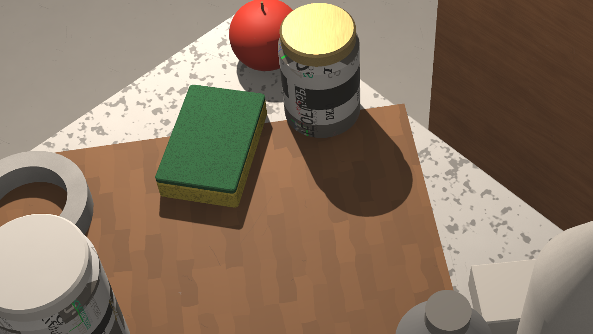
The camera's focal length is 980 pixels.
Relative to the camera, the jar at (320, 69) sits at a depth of 84.6 cm.
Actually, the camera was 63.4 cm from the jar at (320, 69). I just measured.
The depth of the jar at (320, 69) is 63.4 cm.
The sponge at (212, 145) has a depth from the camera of 66.6 cm.
